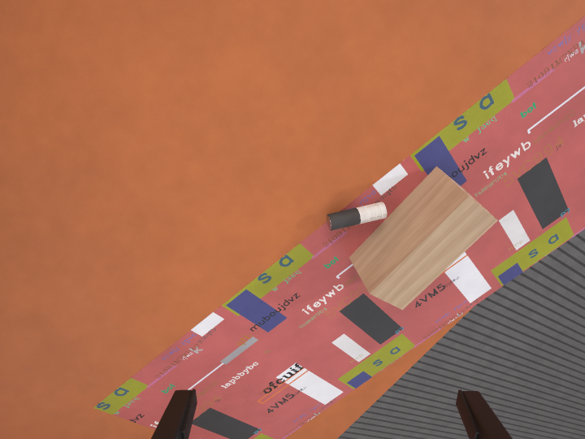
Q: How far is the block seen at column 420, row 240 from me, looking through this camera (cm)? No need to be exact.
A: In camera coordinates, the block seen at column 420, row 240 has a depth of 37cm.
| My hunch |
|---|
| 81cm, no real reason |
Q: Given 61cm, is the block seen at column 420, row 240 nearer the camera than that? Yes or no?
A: yes
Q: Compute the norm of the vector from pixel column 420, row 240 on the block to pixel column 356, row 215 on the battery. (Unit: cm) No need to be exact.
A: Measured in 3D, the distance from pixel column 420, row 240 on the block to pixel column 356, row 215 on the battery is 6cm.
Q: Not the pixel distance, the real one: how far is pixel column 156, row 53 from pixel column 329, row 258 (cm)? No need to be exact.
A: The 3D distance between pixel column 156, row 53 and pixel column 329, row 258 comes to 23cm.
